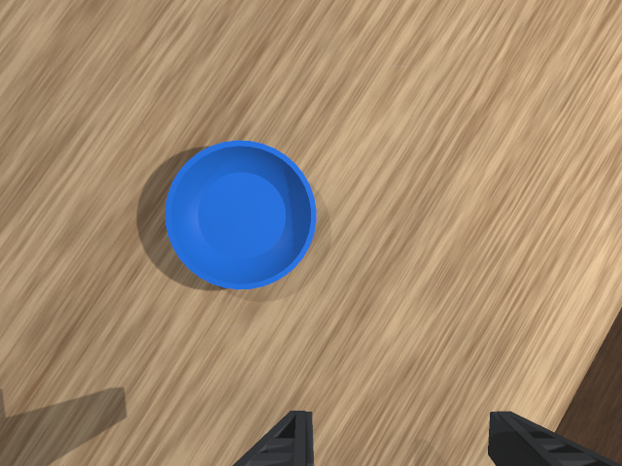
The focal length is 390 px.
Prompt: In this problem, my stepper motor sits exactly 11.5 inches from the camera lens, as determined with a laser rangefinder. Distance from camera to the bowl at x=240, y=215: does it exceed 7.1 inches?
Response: Yes.

